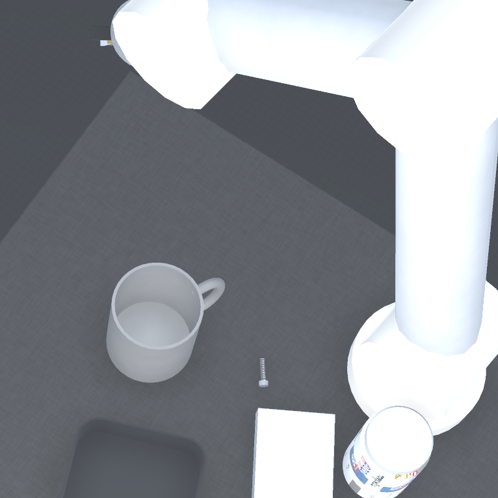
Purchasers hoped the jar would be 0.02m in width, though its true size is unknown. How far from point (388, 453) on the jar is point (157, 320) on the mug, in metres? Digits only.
0.29
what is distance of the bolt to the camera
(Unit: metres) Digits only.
1.68
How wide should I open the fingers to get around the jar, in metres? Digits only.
0.07
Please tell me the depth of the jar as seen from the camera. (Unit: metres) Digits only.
1.55
